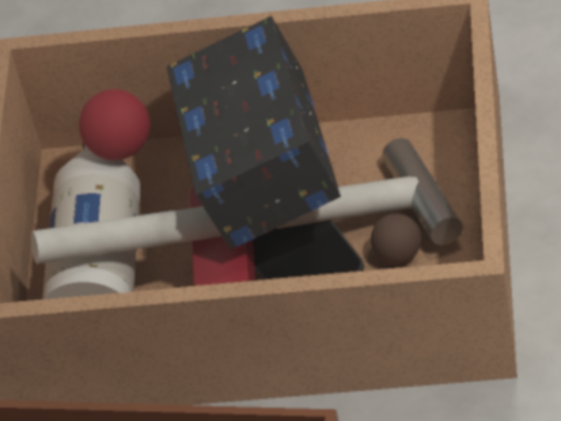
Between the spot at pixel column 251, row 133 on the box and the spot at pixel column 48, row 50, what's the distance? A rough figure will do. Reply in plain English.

Measured in 3D, the distance from the spot at pixel column 251, row 133 on the box to the spot at pixel column 48, row 50 is 0.2 meters.

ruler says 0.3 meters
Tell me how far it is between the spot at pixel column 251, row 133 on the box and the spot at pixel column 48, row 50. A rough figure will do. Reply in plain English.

Measured in 3D, the distance from the spot at pixel column 251, row 133 on the box to the spot at pixel column 48, row 50 is 0.3 meters.

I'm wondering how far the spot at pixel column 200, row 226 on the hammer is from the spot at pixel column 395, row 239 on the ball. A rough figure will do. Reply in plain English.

The 3D distance between the spot at pixel column 395, row 239 on the ball and the spot at pixel column 200, row 226 on the hammer comes to 0.2 meters.

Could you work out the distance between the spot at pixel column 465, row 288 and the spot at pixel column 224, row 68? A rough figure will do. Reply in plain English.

The 3D distance between the spot at pixel column 465, row 288 and the spot at pixel column 224, row 68 comes to 0.4 meters.

